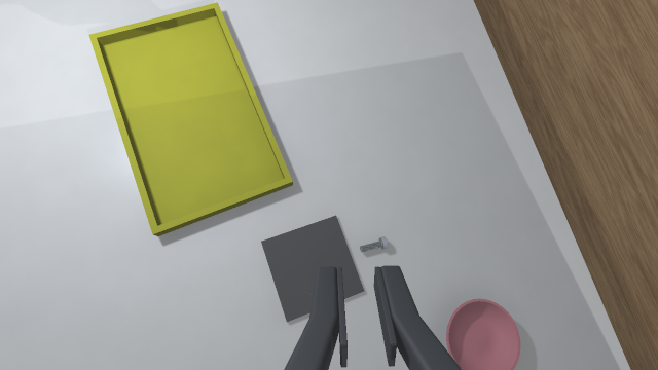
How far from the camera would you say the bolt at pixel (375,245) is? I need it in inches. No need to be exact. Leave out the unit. 17
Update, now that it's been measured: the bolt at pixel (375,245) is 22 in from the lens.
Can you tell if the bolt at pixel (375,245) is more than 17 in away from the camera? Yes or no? yes
